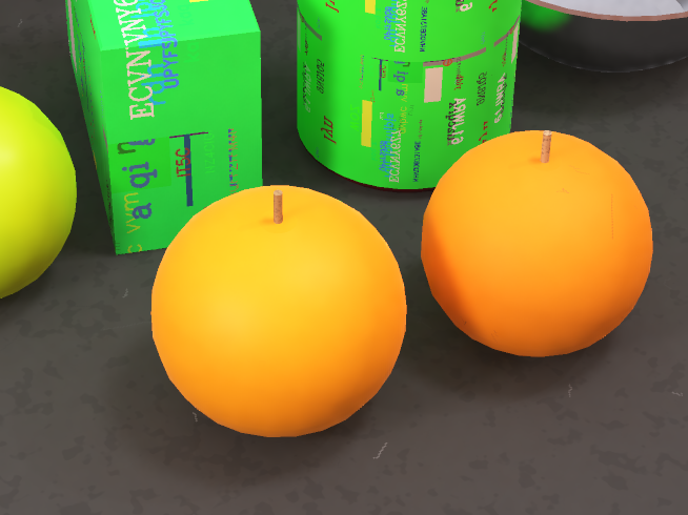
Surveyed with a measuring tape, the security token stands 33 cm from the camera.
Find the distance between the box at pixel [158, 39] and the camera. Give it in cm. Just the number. 59
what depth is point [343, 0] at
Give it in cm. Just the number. 61.9
